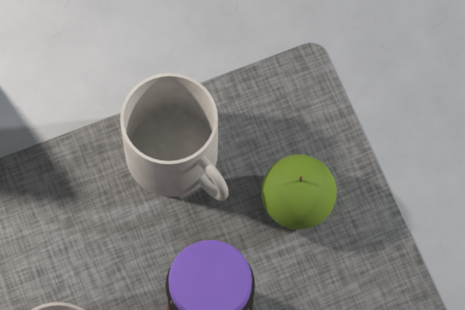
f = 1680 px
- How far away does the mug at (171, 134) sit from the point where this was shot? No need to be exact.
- 1.6 m
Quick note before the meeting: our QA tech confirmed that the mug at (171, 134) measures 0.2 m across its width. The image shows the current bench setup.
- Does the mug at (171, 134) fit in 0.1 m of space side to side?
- no
